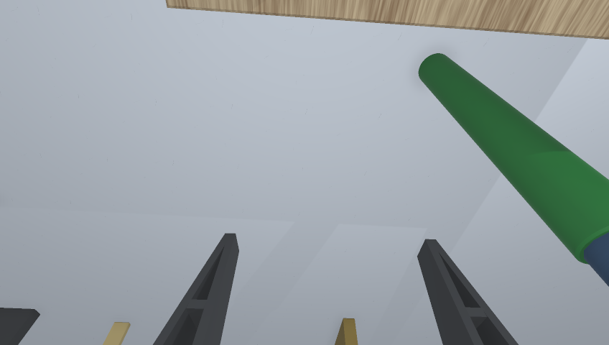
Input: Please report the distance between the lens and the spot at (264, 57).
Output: 81.4 cm or so.
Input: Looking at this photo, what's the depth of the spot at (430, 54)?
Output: It's 80.2 cm away.
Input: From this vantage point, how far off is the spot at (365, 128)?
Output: It's about 95.4 cm away.
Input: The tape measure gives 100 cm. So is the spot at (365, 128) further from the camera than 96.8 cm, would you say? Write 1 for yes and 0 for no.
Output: 1
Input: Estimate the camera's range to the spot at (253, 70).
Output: That's 87.7 cm.
